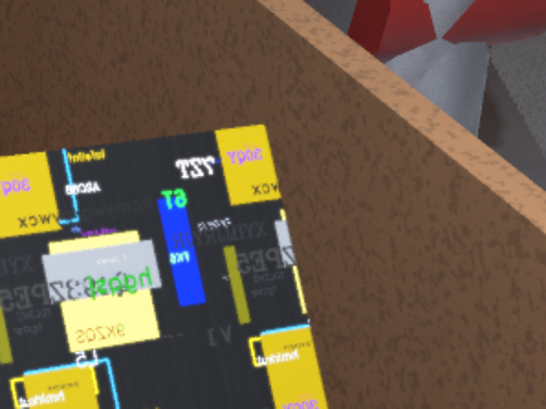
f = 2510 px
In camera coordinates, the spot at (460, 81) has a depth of 94cm.
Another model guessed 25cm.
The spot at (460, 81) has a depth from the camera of 94cm.
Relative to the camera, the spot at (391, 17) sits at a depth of 89cm.
